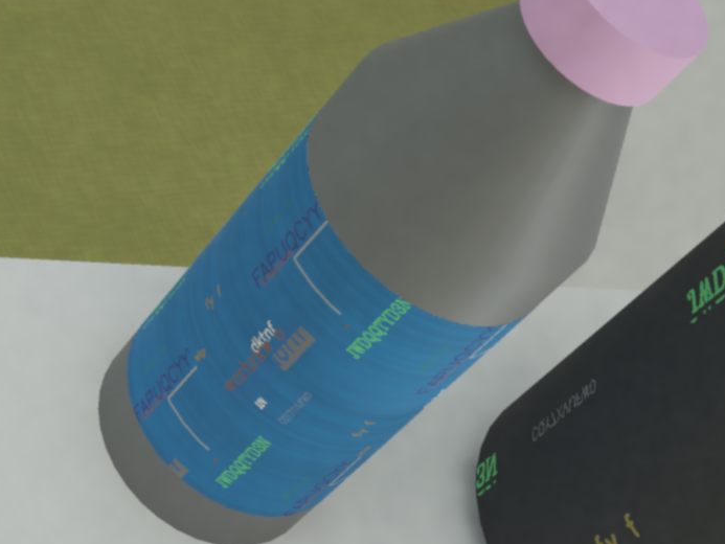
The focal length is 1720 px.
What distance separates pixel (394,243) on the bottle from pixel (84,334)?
Close to 11.1 cm.
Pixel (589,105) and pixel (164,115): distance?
I'd say 114.9 cm.
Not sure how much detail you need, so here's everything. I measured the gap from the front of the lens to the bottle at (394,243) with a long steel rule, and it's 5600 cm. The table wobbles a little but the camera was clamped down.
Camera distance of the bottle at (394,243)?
I think there's been a mix-up: it looks like 30.8 cm, not 5600 cm.
